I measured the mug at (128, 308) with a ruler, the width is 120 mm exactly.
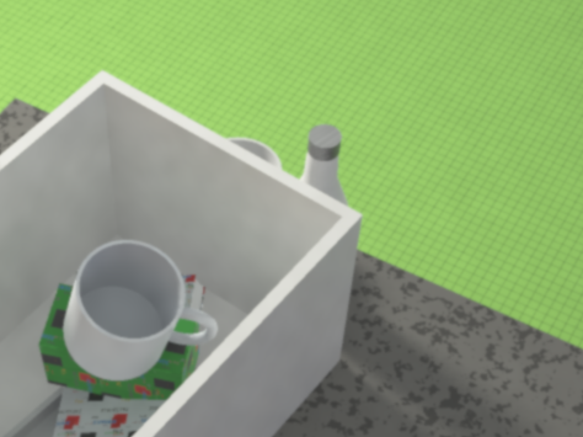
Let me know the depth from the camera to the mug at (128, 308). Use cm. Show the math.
Actual size ≈ 12.0 cm (from the question)
Edges: (63, 338), (183, 280)
Size in pixels = √((183 - 63)² + (338 - 280)²) = 133 px
Focal length ≈ 1240 px
Distance = focal length · actual size / size in pixels = 1240 · 12.0 / 133 = 111.9 cm
